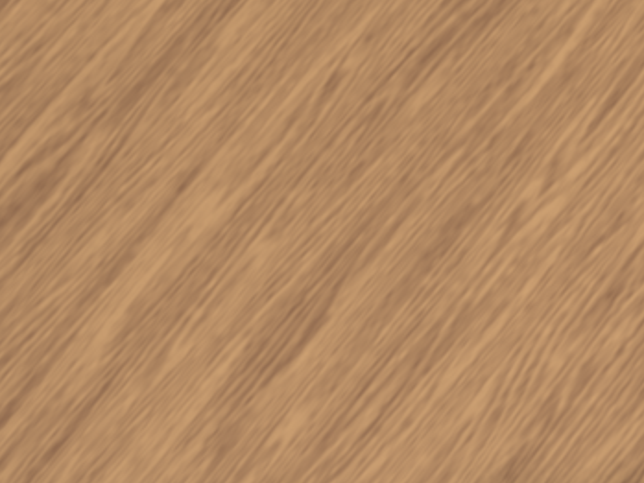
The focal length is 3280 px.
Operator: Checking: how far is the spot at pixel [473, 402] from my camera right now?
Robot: In camera coordinates, the spot at pixel [473, 402] has a depth of 5.4 ft.
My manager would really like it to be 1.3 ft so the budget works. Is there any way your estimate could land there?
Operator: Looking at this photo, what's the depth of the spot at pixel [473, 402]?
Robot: The camera is separated from the spot at pixel [473, 402] by 5.4 ft.
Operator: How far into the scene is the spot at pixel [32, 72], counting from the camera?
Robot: The z-distance from the camera to the spot at pixel [32, 72] is 5.8 ft.
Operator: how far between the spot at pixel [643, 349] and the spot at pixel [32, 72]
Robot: Measured point to point, the spot at pixel [643, 349] and the spot at pixel [32, 72] are 1.2 ft apart.
